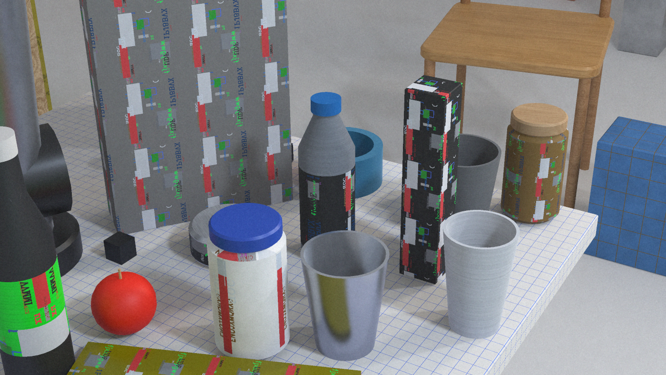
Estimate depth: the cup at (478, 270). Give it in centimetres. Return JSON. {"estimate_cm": 83}
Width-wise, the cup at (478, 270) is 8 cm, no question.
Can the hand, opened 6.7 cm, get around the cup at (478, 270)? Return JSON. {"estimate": false}
